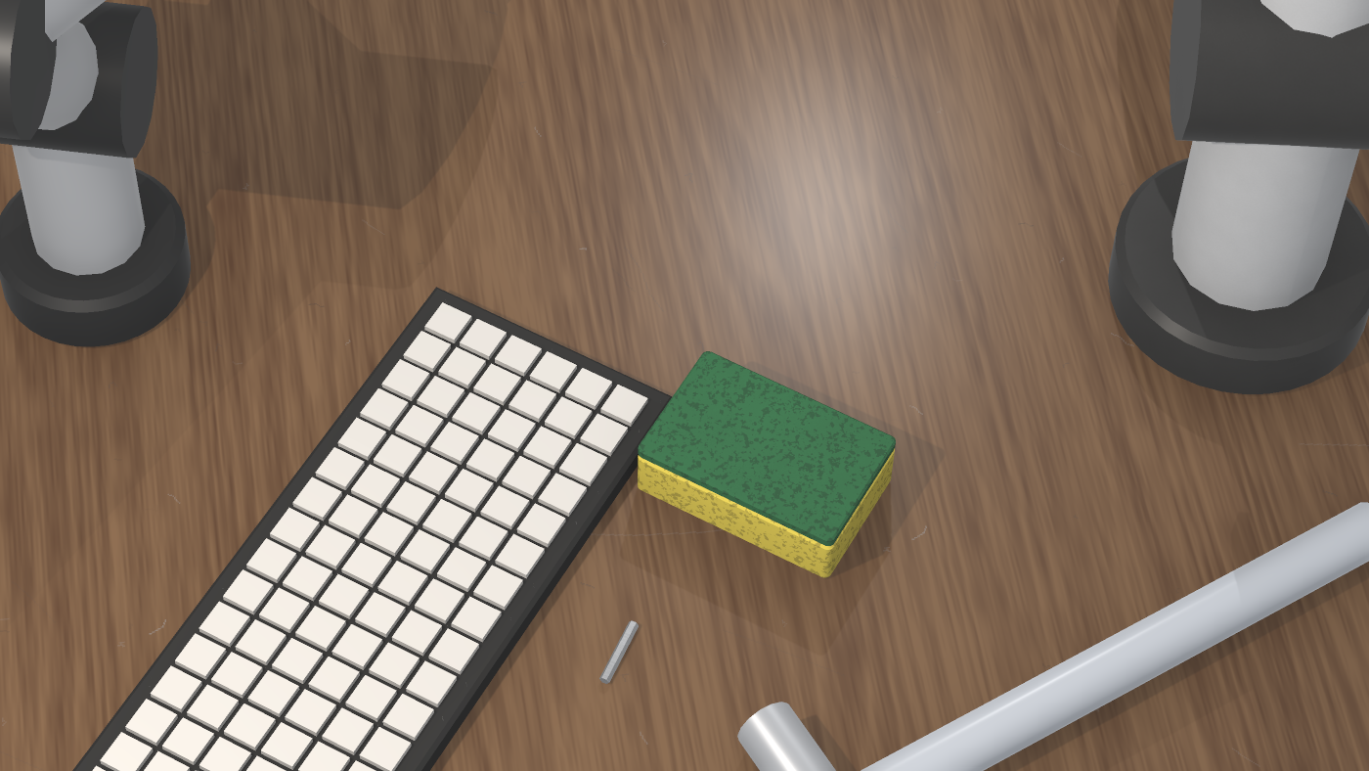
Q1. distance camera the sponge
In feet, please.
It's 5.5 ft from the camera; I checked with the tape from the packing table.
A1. 5.5

